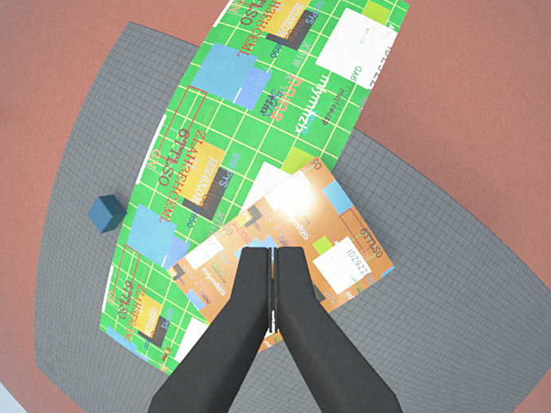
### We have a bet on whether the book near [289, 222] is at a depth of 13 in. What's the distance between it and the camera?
10.2 in

